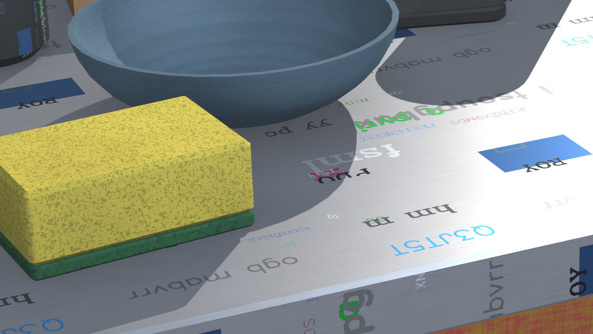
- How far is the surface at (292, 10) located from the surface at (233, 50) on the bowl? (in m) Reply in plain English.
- Measured in 3D, the distance from the surface at (233, 50) on the bowl to the surface at (292, 10) is 0.035 metres.
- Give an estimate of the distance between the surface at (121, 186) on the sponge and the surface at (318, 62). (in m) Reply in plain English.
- The direct distance between the surface at (121, 186) on the sponge and the surface at (318, 62) works out to 0.127 metres.
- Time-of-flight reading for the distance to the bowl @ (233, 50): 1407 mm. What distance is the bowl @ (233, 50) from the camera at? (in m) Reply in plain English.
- The camera sees the bowl @ (233, 50) at a depth of 1.407 metres.
